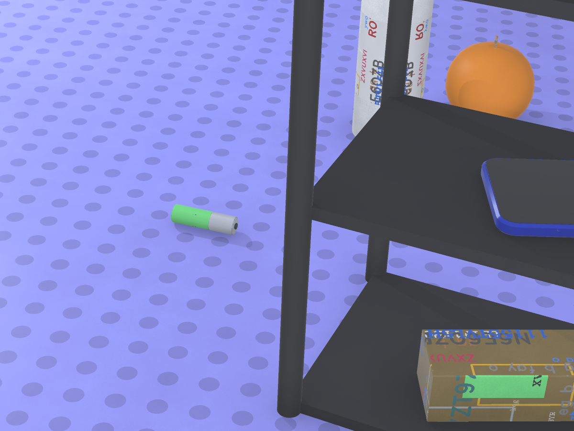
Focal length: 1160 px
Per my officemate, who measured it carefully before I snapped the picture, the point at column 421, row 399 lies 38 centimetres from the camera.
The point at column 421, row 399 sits 38 centimetres from the camera.
